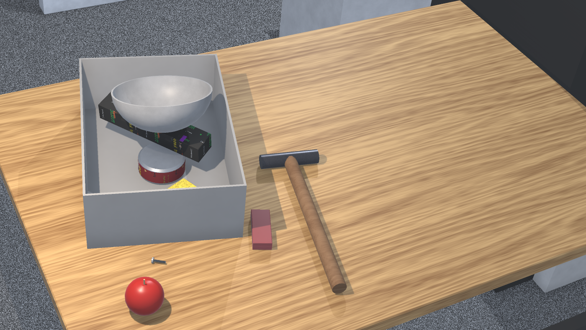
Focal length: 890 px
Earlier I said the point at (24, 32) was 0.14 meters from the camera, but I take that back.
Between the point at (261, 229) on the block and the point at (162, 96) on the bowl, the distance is 0.33 meters.
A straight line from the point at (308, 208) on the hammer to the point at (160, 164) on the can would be 0.28 meters long.
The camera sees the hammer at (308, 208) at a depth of 1.56 meters.
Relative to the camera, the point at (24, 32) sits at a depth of 3.21 meters.
